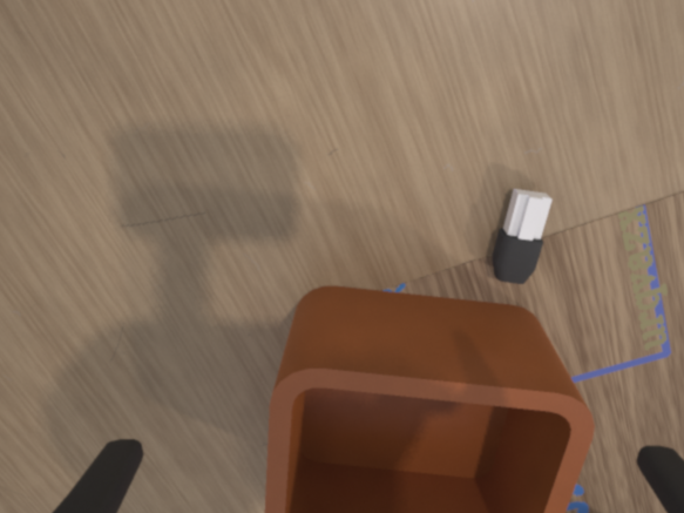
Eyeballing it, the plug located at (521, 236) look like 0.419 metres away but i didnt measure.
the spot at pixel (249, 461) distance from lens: 0.244 metres
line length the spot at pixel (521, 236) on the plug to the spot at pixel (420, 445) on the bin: 0.106 metres
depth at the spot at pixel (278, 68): 0.176 metres
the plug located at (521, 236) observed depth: 0.181 metres
